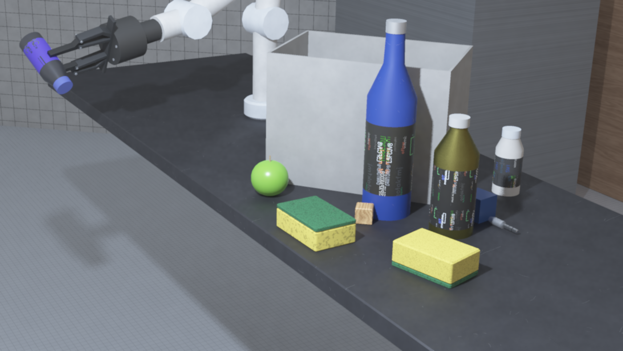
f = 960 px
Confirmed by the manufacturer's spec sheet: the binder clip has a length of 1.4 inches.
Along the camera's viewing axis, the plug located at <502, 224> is 56.9 inches out.
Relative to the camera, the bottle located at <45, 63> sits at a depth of 63.8 inches.
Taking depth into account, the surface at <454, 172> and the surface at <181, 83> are 39.4 inches apart.
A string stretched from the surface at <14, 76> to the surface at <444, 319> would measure 129.1 inches.
